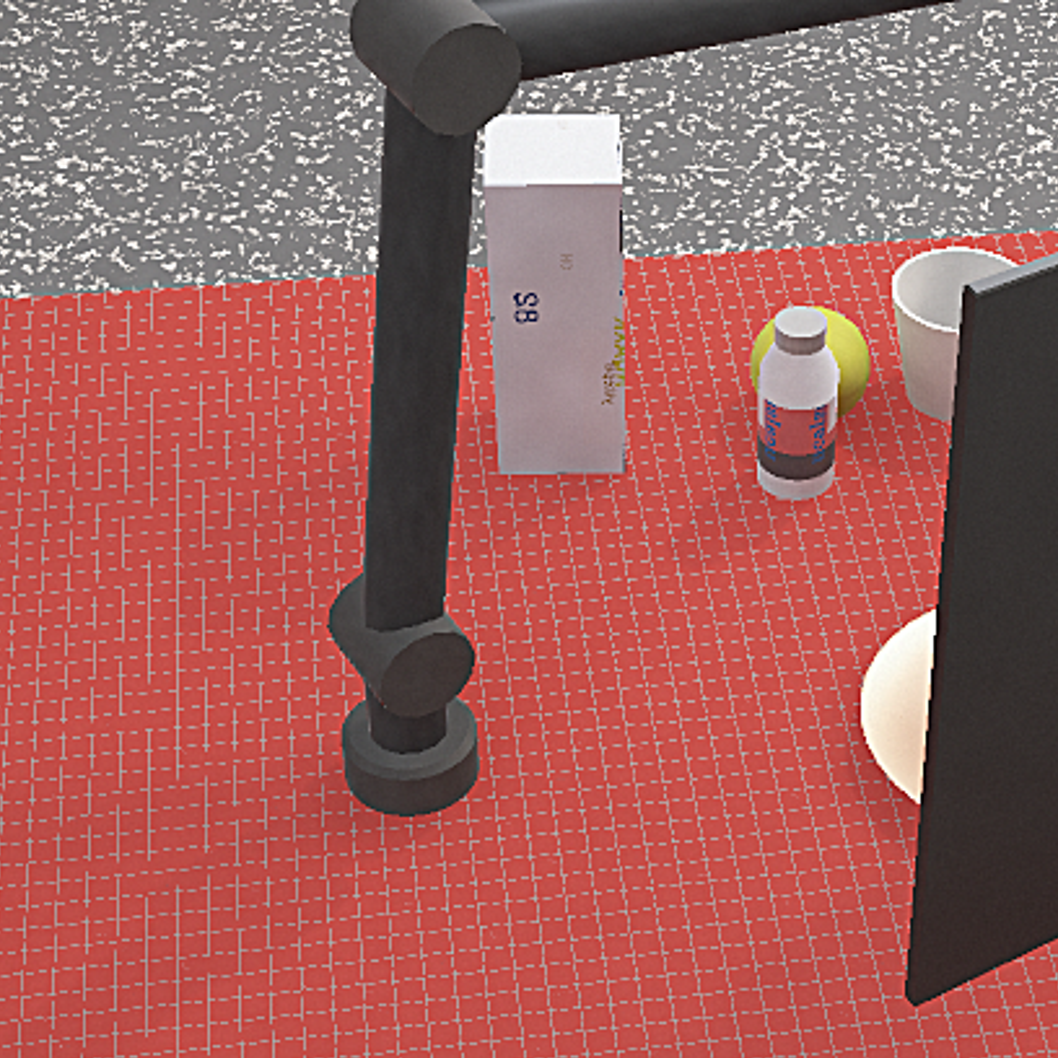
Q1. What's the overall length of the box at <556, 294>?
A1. It's about 0.7 ft long.

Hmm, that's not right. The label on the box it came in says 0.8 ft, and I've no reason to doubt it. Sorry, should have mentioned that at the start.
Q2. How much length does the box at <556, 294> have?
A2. It's 0.8 ft long.

